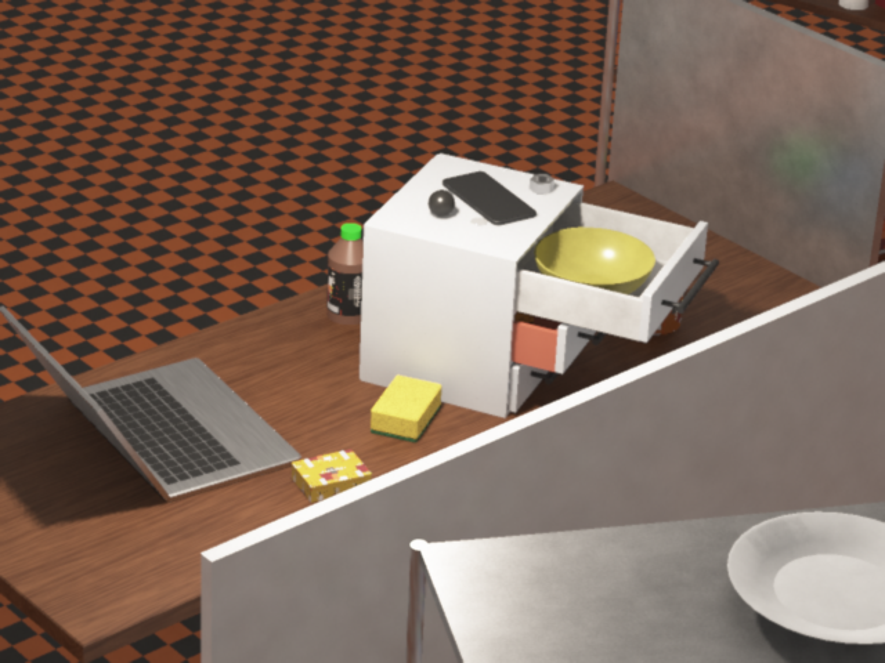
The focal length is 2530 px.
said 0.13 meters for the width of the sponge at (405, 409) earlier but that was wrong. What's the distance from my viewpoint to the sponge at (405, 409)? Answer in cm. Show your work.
Real size ~ 8.8 cm
Edges: (377, 402), (435, 415)
Size in pixels = sqrt((435 - 377)**2 + (415 - 402)**2) = 59 px
Depth = focal length * real size / size in pixels = 2530 * 8.8 / 59 = 377.4 cm
